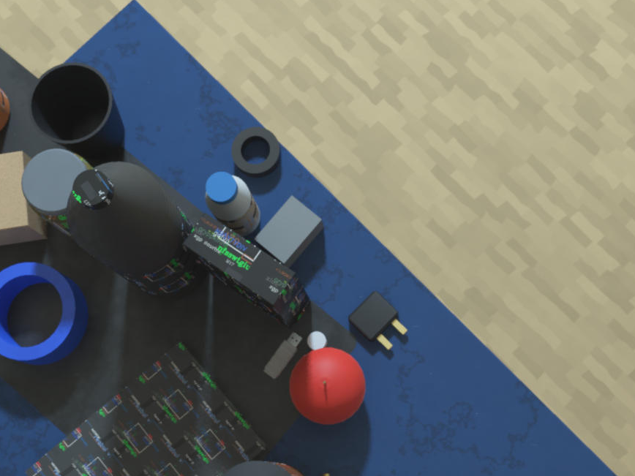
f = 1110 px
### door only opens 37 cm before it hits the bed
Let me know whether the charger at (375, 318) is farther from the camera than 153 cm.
no

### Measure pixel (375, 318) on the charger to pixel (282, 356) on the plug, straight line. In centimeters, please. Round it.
10 cm

